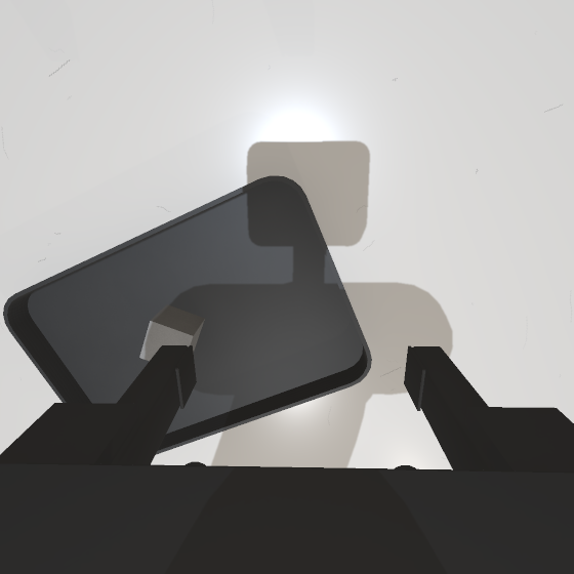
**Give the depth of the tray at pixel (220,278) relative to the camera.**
18.9 centimetres.

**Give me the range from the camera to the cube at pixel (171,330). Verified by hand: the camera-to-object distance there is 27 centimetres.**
It's 27 centimetres away.

